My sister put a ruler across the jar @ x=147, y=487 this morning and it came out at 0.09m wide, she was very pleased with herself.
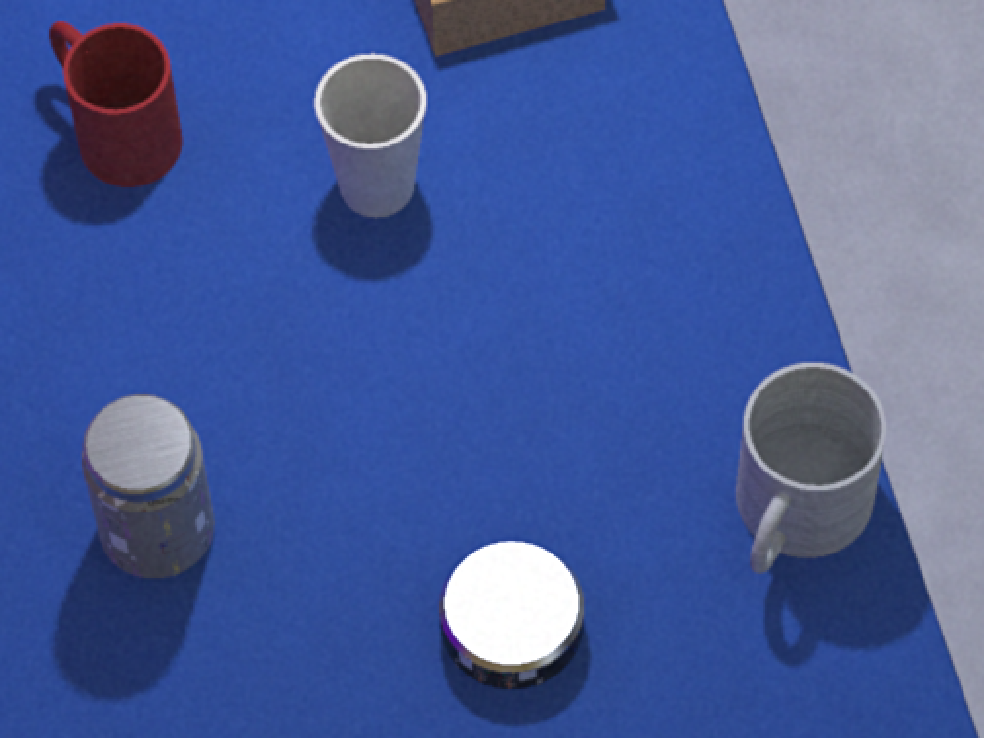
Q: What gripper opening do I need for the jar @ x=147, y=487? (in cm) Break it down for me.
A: Real span ≈ 9.0 cm (your figure)
There's nothing to calculate: the width is 9.0 cm.
